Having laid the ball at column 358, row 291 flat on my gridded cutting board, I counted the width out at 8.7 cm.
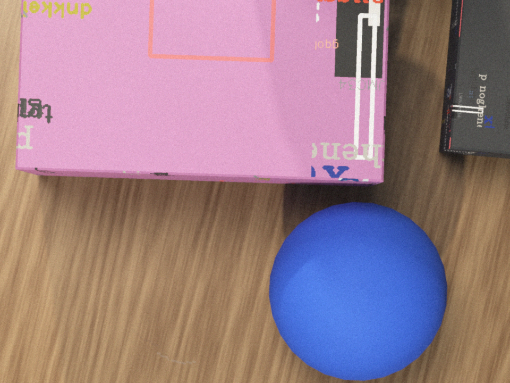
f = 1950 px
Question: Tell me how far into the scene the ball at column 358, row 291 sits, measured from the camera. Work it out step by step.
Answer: Real size = 8.7 cm (from the question)
Edges: (277, 325), (439, 257)
Size in the image = sqrt((439 - 277)**2 + (325 - 257)**2) = 176 px
Depth = focal length * real size / size in the image = 1950 * 8.7 / 176 = 96.4 cm
